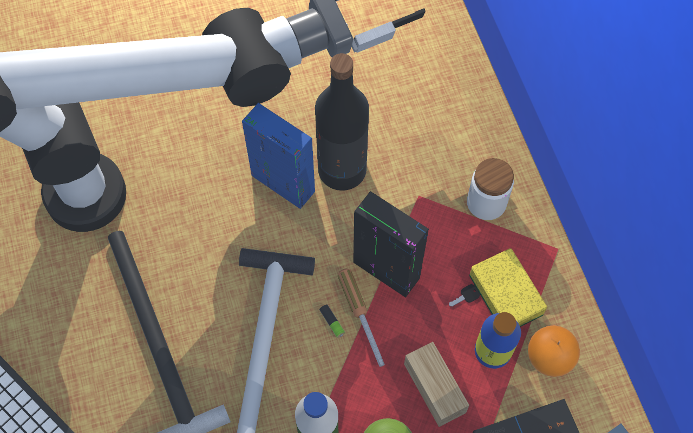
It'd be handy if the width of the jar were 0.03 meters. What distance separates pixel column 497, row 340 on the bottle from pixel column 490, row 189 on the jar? ~0.23 meters.
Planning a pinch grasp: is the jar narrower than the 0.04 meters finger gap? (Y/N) N.
